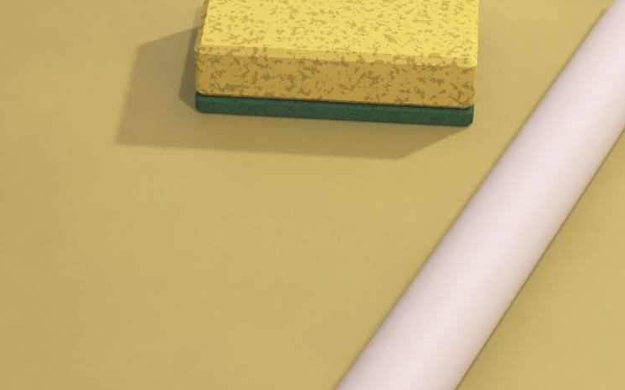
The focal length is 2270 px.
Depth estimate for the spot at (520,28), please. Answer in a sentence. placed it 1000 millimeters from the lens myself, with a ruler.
The stated value is 1000 millimeters.
